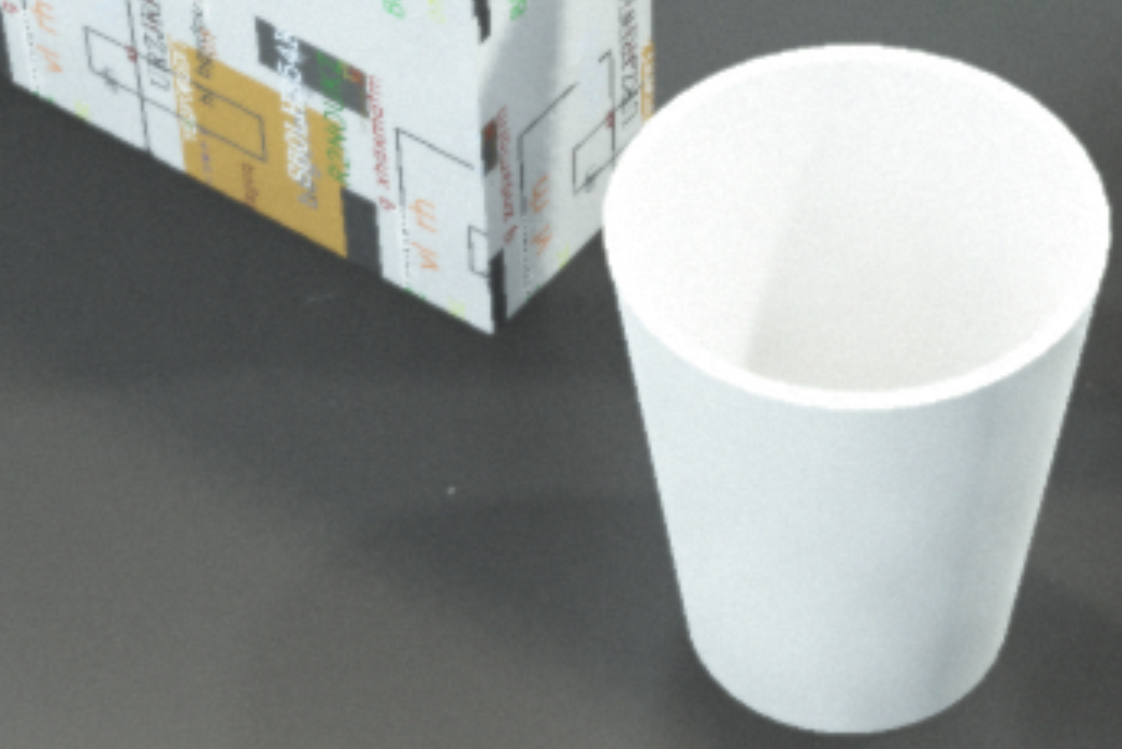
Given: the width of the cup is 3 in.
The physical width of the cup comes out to 3 in.
